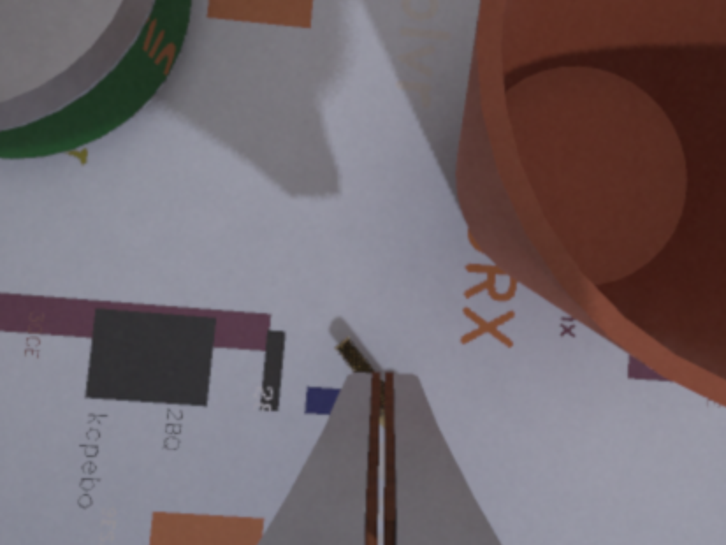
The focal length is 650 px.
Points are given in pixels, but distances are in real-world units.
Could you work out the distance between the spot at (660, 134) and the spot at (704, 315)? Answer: Around 2.5 in.
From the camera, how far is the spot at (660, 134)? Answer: Maybe 6.6 in.
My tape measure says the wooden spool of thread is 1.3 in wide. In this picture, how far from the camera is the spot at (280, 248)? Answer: The spot at (280, 248) sits about 6.6 in away.
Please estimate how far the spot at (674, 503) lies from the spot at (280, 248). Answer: Close to 4.8 in.
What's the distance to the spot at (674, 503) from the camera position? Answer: Roughly 6.7 in.
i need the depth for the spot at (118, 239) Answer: Maybe 6.5 in.
